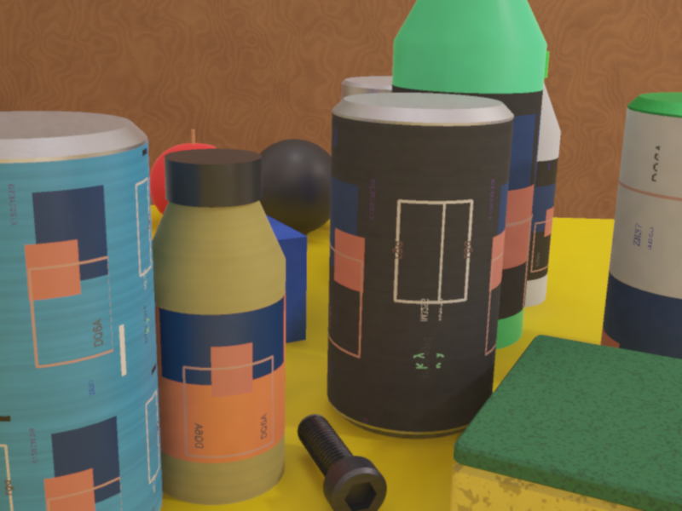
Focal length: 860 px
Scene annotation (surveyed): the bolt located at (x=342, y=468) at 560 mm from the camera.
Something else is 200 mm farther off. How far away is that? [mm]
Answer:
760
